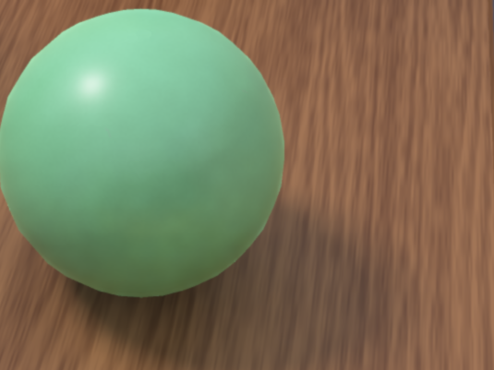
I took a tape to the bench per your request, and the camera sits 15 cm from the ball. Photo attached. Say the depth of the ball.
15 cm
